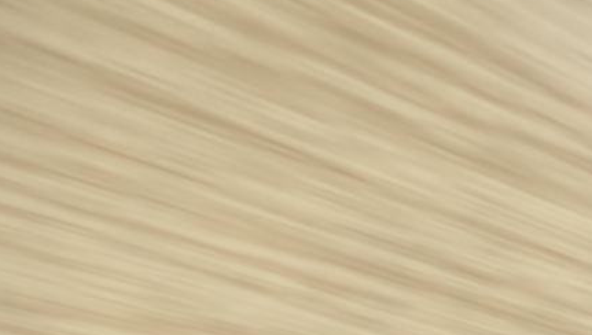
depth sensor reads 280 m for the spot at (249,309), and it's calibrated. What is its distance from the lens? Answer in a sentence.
I think there's been a mix-up: it looks like 277 millimeters, not 280 m.
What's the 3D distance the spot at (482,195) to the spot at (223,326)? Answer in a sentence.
They're about 105 millimeters apart.
